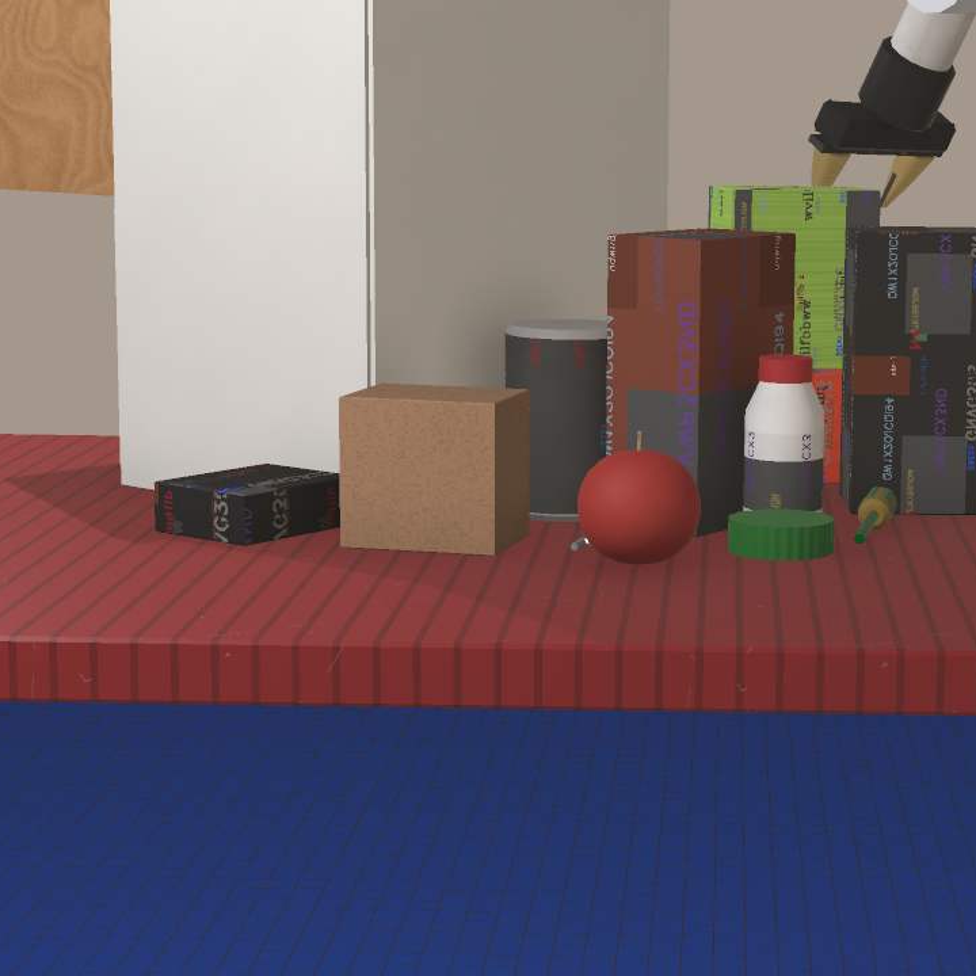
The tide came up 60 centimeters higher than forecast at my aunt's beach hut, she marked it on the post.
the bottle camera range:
136 centimeters
